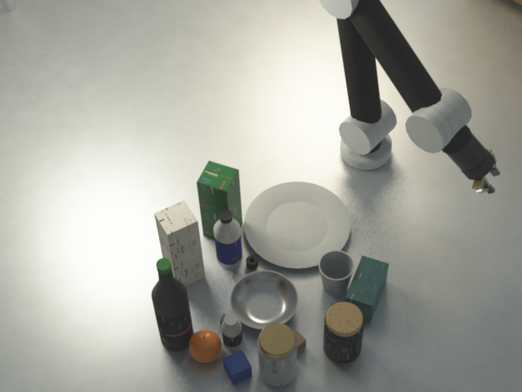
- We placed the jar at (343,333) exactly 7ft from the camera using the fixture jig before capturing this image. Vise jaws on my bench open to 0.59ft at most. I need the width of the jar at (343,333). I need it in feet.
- 0.3ft
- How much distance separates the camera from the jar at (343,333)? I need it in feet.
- 7ft
